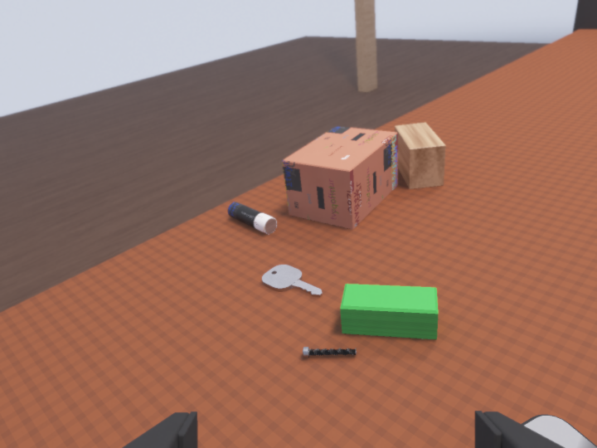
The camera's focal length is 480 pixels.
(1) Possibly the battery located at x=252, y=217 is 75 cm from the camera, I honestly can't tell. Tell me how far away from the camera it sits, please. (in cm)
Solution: around 39.2 centimetres
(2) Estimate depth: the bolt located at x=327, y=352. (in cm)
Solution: around 26.2 centimetres
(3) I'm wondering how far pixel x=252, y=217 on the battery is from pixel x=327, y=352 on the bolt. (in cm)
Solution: around 16 centimetres
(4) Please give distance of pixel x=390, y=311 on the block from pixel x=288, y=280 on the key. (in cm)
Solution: around 8.6 centimetres
